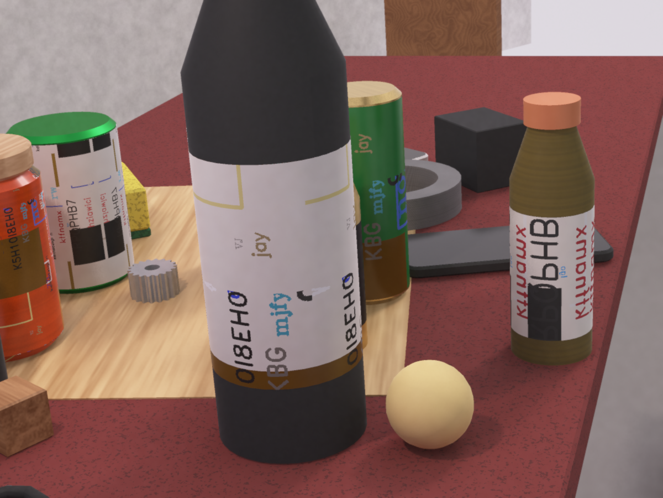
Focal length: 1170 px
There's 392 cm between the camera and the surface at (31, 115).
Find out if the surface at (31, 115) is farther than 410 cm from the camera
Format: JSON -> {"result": false}
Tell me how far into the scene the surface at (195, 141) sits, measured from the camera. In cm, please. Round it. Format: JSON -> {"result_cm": 47}
